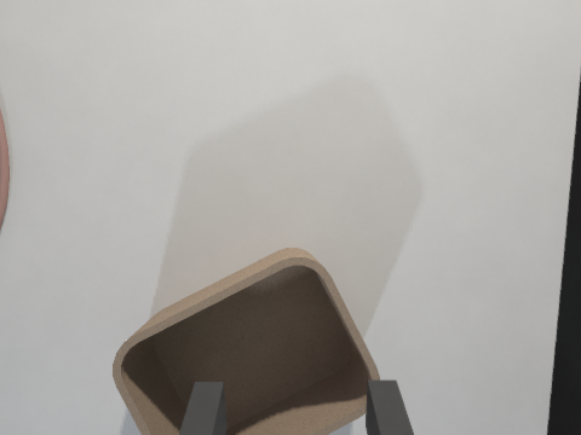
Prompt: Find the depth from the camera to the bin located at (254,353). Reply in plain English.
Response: Estimated at 11.8 inches.

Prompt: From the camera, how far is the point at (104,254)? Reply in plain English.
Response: About 11.7 inches from the camera.

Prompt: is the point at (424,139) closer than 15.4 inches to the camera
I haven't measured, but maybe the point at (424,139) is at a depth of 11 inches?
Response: Yes.

